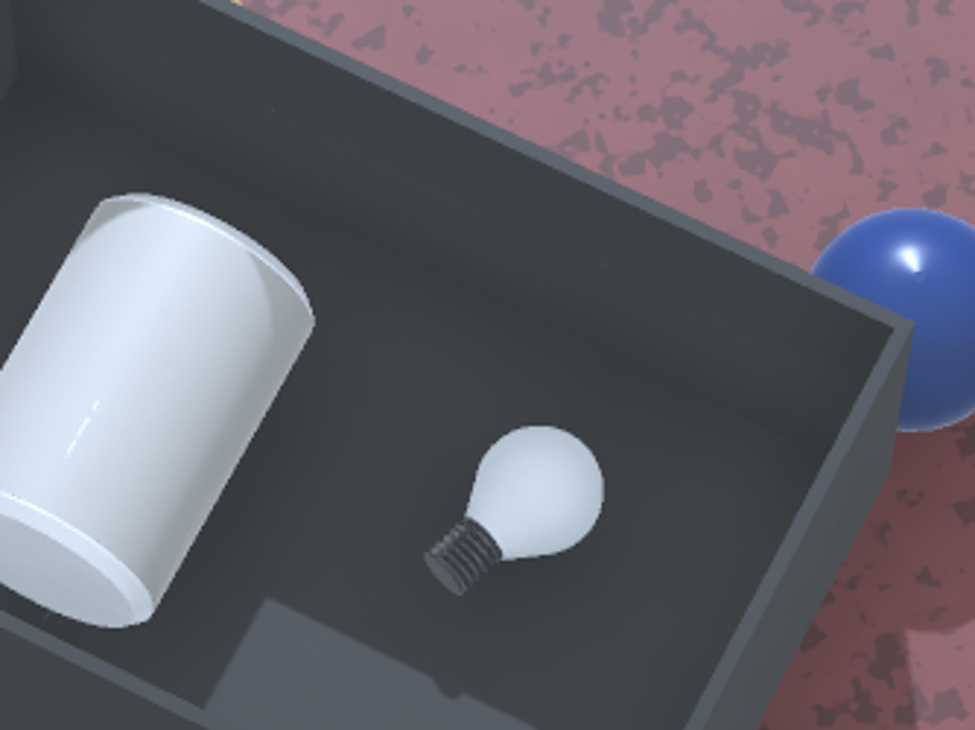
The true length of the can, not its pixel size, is 0.12m.
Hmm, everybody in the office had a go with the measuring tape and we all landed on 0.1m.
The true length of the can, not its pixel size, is 0.1m.
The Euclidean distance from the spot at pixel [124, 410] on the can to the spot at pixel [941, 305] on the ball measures 0.19m.
